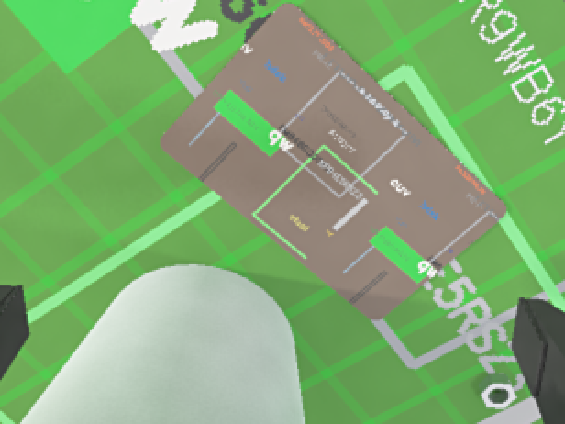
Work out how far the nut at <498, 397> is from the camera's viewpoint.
22.8 centimeters
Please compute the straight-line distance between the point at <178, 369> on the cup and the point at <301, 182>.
6.5 centimeters
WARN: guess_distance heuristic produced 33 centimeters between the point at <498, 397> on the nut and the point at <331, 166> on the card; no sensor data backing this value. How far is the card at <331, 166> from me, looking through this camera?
19.7 centimeters
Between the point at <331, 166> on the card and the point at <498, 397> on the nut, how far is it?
9.6 centimeters
